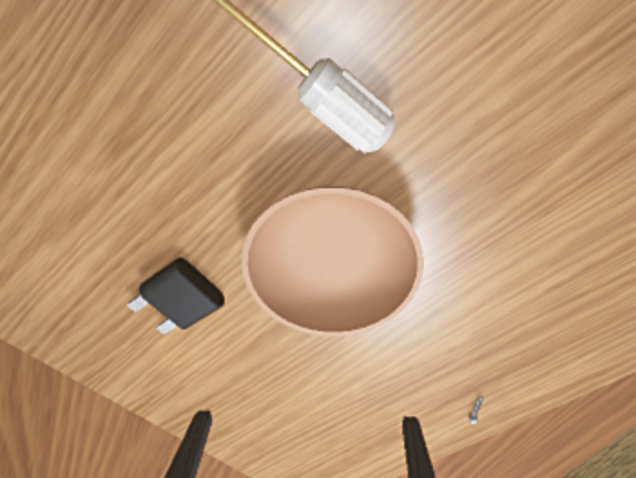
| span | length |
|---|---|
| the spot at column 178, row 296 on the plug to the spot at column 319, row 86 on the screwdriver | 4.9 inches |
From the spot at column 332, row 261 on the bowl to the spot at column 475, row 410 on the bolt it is 5.6 inches.
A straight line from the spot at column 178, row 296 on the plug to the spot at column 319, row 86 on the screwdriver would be 4.9 inches long.
